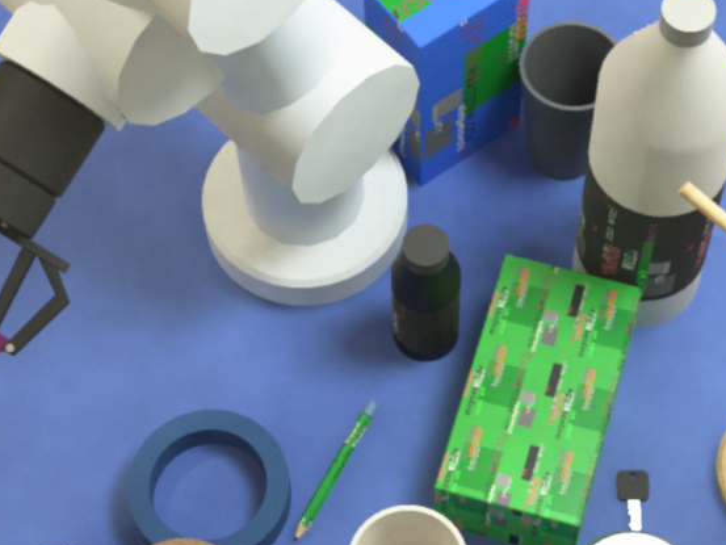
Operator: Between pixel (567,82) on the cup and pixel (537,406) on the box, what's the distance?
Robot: They're about 0.8 ft apart.
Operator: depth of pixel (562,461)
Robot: About 4 ft from the camera.
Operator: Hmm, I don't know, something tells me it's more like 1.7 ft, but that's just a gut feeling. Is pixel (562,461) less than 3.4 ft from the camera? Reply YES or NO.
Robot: NO
